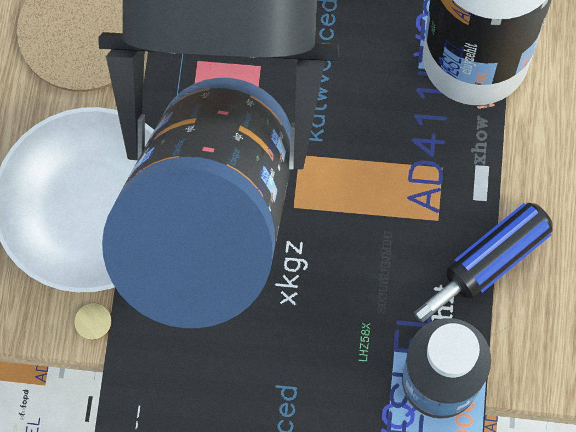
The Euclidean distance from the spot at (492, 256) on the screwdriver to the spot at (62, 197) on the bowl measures 300 mm.
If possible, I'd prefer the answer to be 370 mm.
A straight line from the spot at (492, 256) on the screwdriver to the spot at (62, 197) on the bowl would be 300 mm long.
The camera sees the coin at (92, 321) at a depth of 947 mm.
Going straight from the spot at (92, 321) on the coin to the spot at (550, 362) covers 311 mm.
